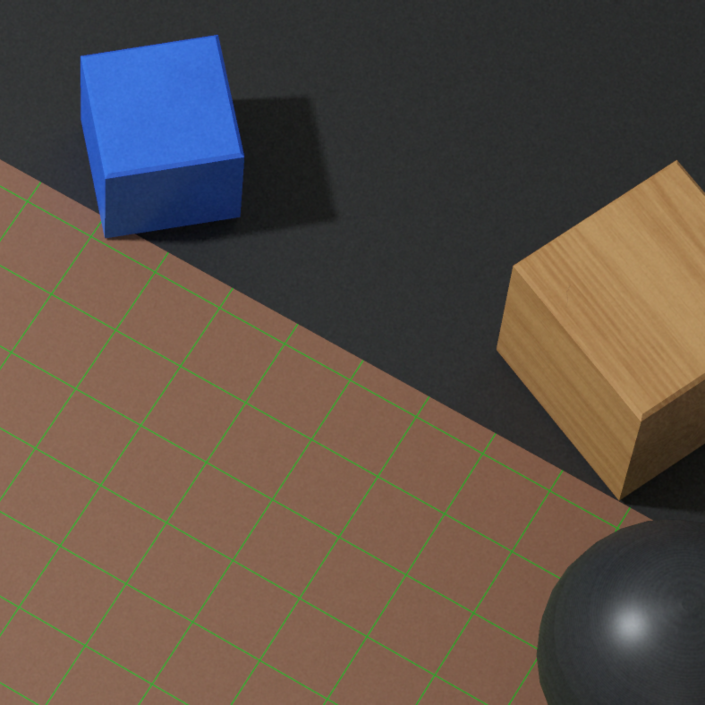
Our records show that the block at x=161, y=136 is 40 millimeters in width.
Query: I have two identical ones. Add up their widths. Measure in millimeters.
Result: 80 millimeters.
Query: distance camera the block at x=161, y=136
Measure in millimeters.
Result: 1149 millimeters.
